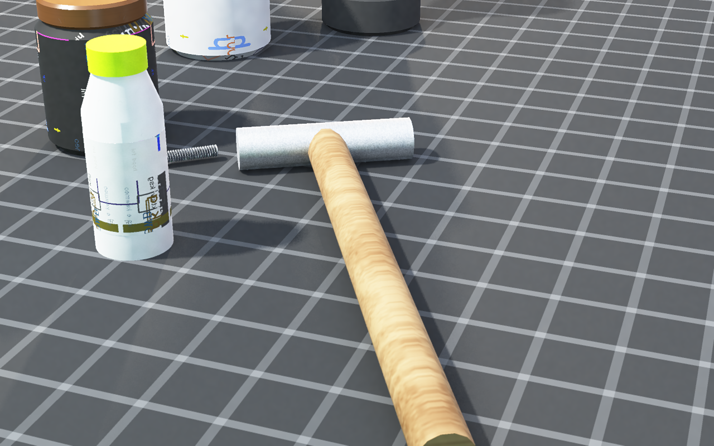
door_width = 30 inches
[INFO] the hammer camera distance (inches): 22
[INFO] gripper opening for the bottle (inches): 1.6
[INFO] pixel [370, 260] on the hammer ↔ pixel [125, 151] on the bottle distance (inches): 5.4
